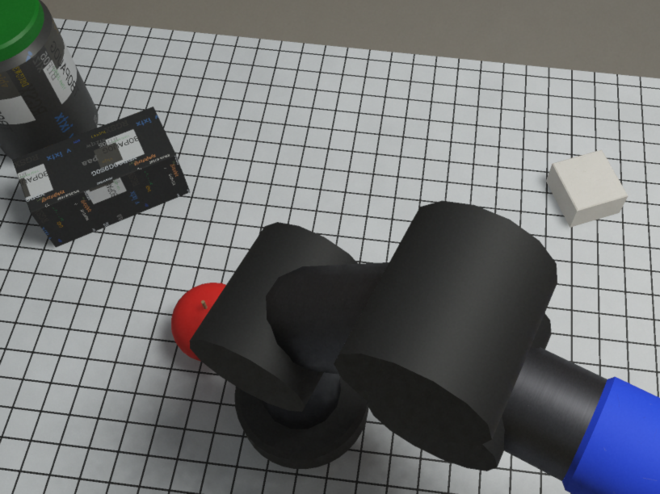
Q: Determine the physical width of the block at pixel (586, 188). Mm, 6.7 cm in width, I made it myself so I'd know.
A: 6.7 cm
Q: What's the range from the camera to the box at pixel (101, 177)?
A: 79 cm
